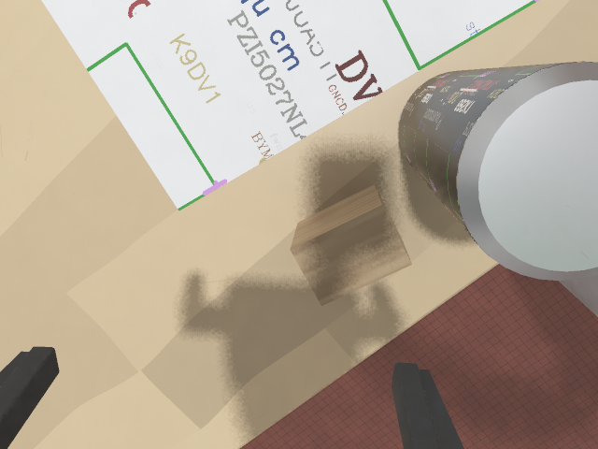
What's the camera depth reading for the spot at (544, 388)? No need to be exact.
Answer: The spot at (544, 388) sits about 44 in away.
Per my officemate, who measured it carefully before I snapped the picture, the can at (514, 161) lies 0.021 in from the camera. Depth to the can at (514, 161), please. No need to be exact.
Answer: It looks closer to 5 in, so I'd double-check that 0.021 in.
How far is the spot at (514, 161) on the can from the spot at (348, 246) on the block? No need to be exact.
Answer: ~4 in
